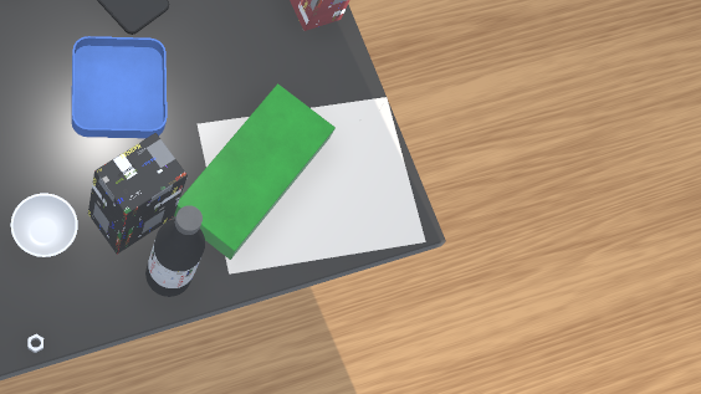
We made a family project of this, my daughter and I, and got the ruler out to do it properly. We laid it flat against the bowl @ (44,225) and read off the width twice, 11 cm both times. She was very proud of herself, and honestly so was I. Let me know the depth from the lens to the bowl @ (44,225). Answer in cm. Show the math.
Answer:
Real size = 11.0 cm, as given
Edge pixels: (11, 225), (77, 225)
Size in pixels = 77 − 11 = 66 px
Focal length ≈ 1400 px
Distance from the camera = focal length × real size ÷ size in pixels = 1400 × 11.0 ÷ 66 = 233.3 cm
